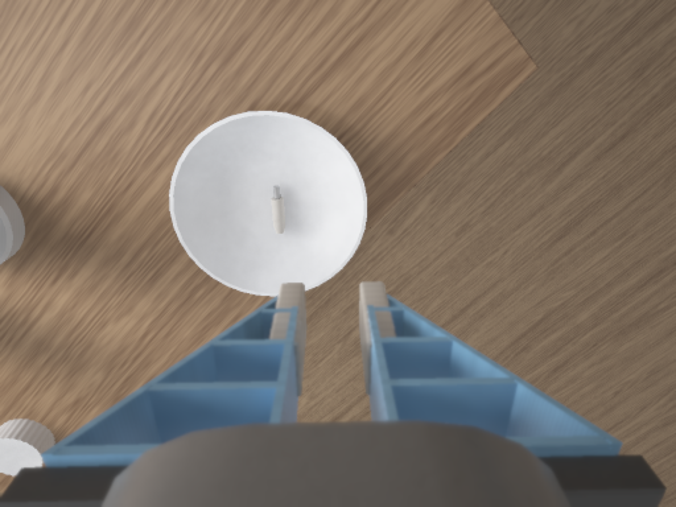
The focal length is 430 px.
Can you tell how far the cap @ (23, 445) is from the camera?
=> About 449 mm.
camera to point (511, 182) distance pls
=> About 1032 mm.
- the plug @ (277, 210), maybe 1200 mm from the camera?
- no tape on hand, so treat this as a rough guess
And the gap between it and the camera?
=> About 366 mm.
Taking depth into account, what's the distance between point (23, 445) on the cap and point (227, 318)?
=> About 258 mm.
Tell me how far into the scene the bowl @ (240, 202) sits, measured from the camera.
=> About 371 mm.
